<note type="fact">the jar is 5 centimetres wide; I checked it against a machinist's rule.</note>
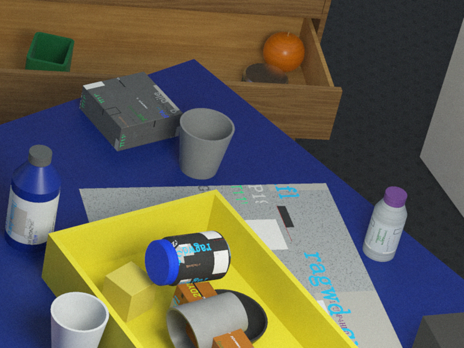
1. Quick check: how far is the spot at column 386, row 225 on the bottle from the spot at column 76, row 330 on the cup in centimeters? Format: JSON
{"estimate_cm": 41}
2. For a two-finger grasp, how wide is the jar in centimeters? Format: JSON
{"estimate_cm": 5}
